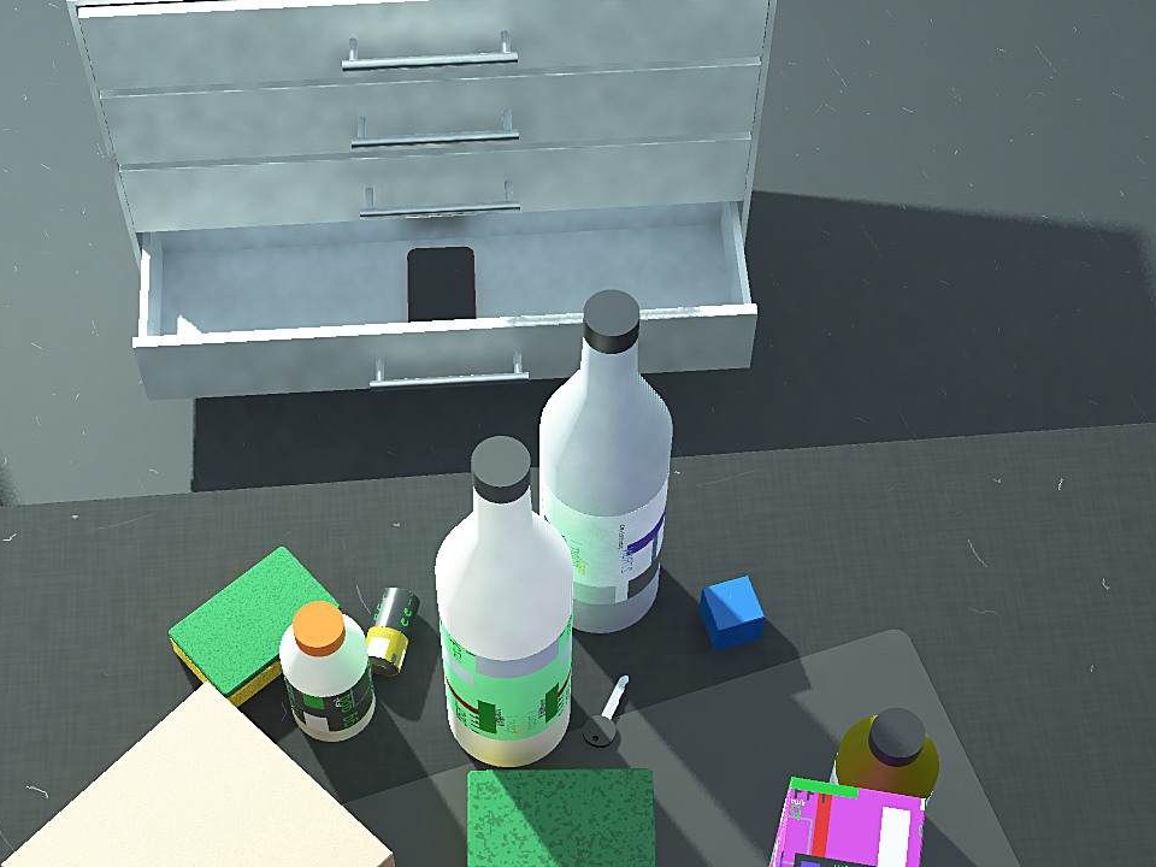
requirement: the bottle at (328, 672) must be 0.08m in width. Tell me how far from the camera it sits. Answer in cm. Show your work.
Physical size ~ 4.9 cm
Edge pixels: (285, 679), (368, 662)
Apparent size = sqrt((368 - 285)**2 + (679 - 662)**2) = 85 px
Focal length ~ 2150 px
Depth = focal length * physical size / apparent size = 2150 * 4.9 / 85 = 123.9 cm
